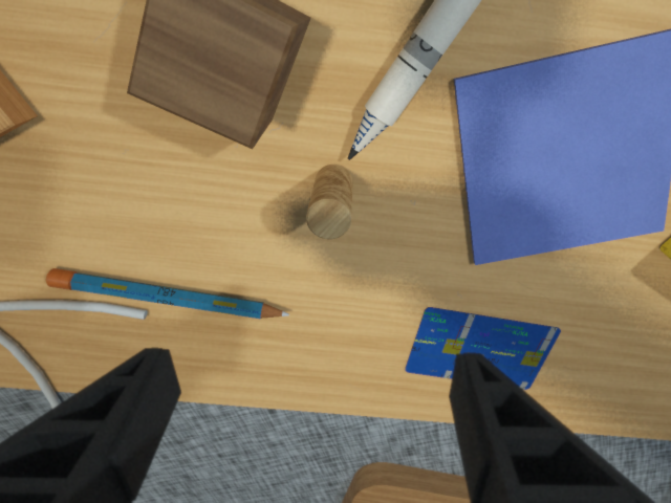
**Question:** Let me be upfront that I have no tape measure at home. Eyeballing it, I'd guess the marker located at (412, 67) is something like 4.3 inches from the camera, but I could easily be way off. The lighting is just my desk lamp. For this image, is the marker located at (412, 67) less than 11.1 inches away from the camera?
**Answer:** yes

